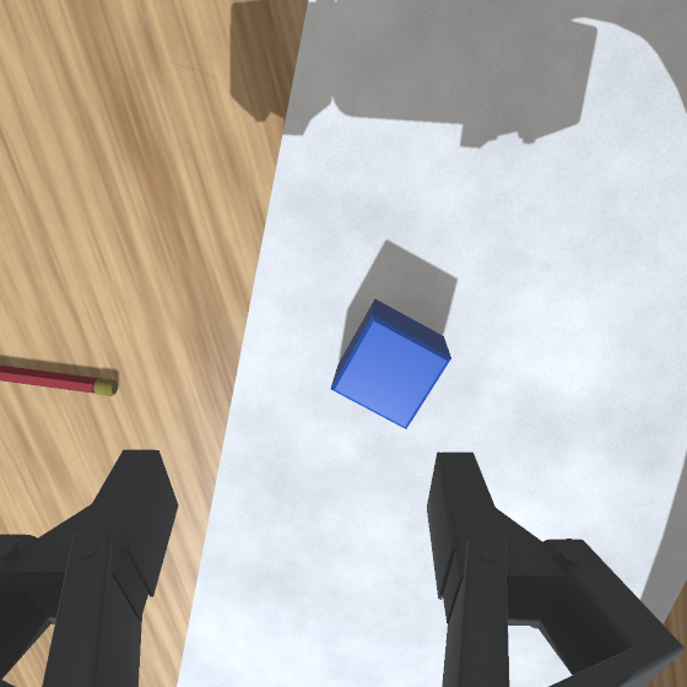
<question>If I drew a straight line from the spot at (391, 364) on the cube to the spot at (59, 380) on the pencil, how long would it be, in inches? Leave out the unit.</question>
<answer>6.3</answer>
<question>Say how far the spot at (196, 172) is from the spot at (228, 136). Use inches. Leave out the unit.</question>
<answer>0.8</answer>
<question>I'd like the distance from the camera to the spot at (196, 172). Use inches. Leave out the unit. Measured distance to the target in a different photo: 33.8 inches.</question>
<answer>8.9</answer>
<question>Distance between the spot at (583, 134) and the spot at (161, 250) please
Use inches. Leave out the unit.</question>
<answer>7.2</answer>
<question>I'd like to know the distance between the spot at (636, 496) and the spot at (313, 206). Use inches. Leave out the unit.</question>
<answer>7.9</answer>
